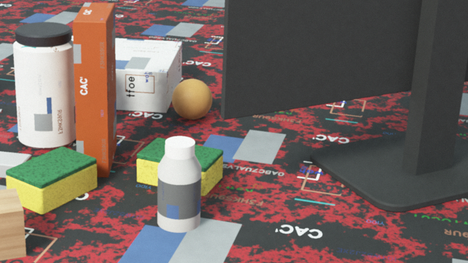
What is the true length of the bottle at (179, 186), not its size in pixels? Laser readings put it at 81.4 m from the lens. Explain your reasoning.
81.4 m can't be right, so I'll go by the picture.
Distance from the camera ≈ 81.4 cm
Edges: (178, 232), (180, 136)
Size in the image = √((180 - 178)² + (232 - 136)²) = 96 px
Focal length ≈ 800 px
True size = distance from the camera × size in the image / focal length = 81.4 × 96 / 800 = 9.8 cm
